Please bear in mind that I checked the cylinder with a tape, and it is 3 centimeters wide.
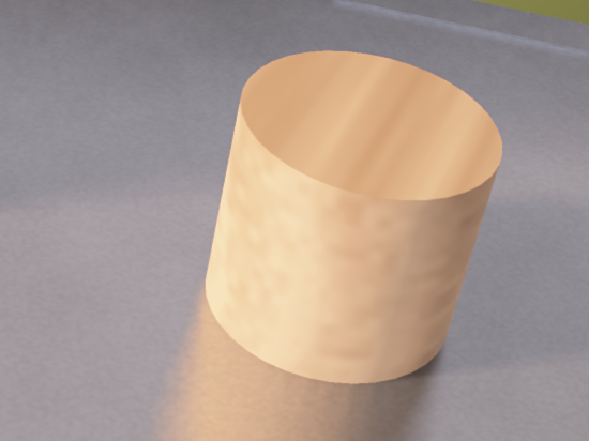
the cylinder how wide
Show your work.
True span: about 3.0 cm (given)
No estimate is needed, so the answer is 3.0 cm.
